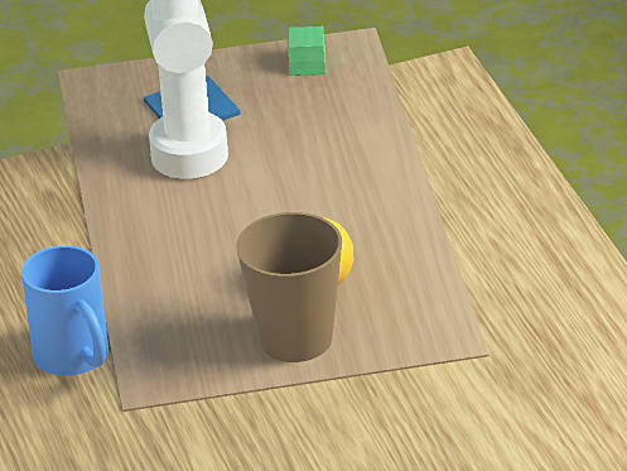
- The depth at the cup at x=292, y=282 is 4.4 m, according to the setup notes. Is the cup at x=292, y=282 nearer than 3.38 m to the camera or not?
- Nope
